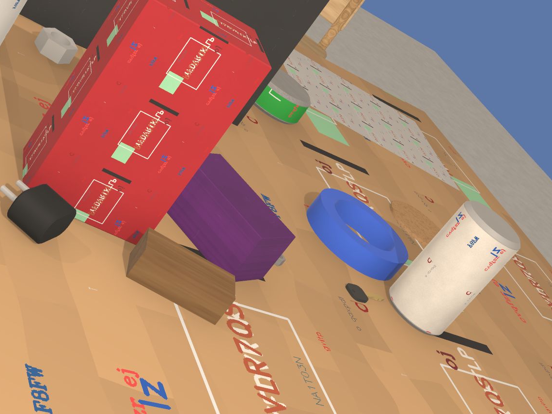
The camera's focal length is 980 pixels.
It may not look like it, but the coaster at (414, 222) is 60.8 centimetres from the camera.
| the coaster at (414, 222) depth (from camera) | 60.8 centimetres |
